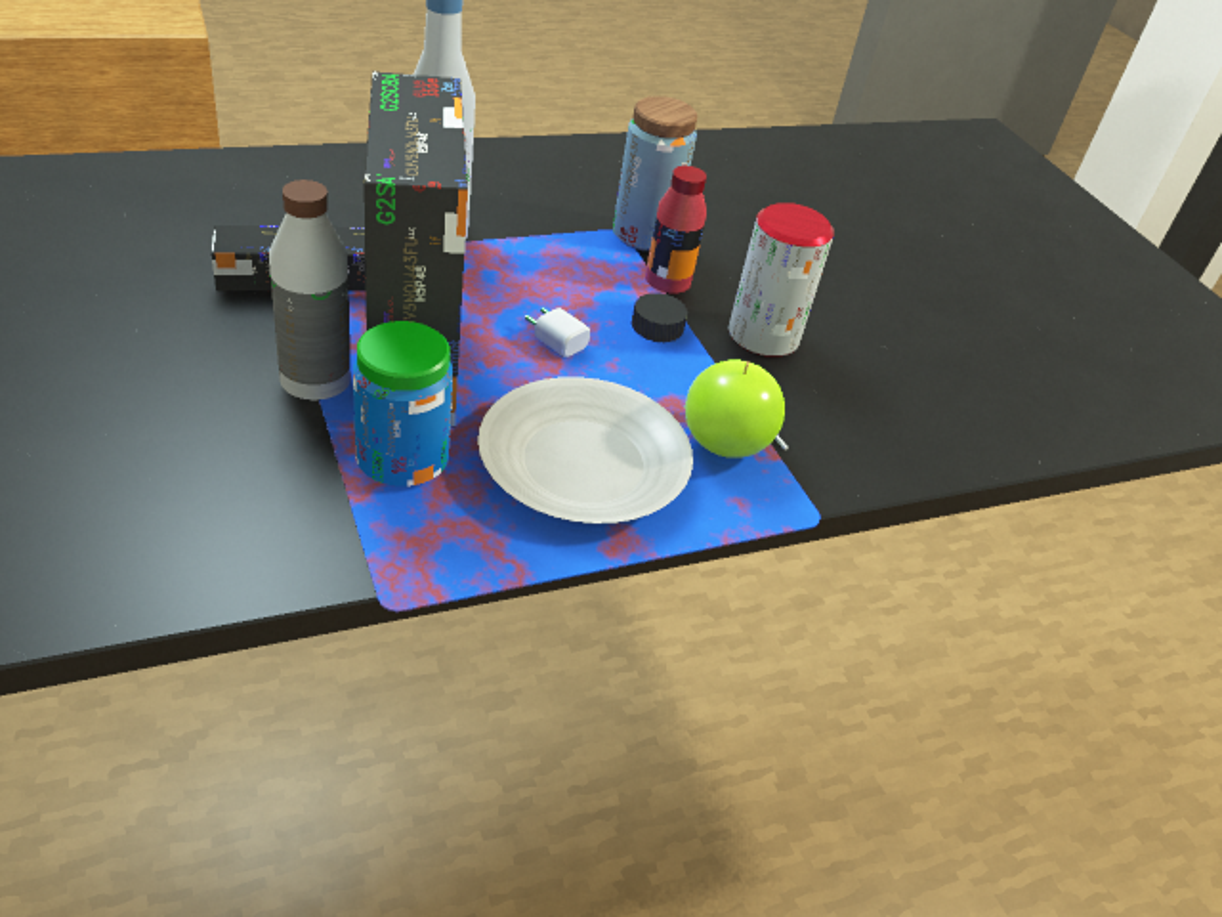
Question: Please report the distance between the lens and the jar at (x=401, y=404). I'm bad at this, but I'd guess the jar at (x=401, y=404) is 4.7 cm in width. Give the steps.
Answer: Actual size ~ 6.5 cm
Edges: (354, 404), (449, 404)
Size in pixels = 449 - 354 = 95 px
Focal length ~ 1080 px
Depth = focal length * actual size / size in pixels = 1080 * 6.5 / 95 = 73.9 cm
